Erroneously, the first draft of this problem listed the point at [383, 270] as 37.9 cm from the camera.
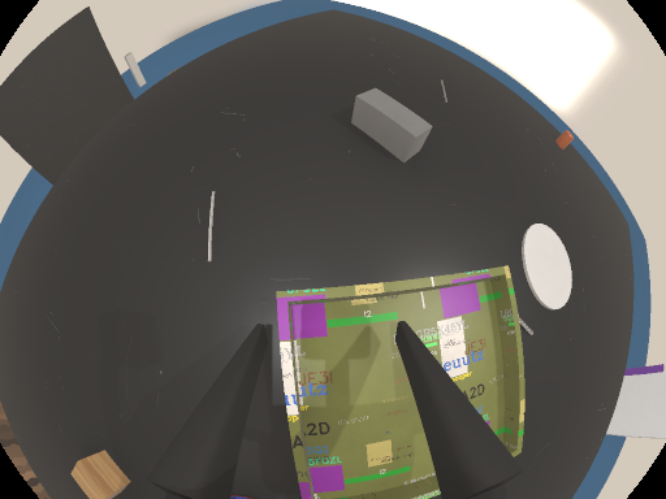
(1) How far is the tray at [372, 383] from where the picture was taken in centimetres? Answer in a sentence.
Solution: The distance between the lens and the tray at [372, 383] is 14.7 cm.
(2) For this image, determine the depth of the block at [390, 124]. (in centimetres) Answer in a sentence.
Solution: The z-distance from the camera to the block at [390, 124] is 19.3 cm.
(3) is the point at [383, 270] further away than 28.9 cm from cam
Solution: Nope
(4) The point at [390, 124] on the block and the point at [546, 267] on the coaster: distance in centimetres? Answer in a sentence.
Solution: The straight-line distance between the point at [390, 124] on the block and the point at [546, 267] on the coaster is 22.5 cm.
